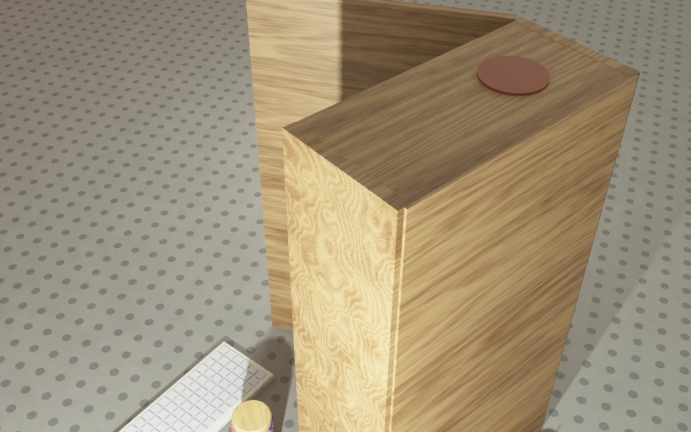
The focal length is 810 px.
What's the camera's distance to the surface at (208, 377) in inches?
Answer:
about 59 in
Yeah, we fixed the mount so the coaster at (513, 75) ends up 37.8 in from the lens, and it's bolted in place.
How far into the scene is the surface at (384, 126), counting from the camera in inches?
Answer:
about 34.9 in
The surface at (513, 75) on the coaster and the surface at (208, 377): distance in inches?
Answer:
about 33.2 in
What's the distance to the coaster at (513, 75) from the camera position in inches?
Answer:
37.8 in
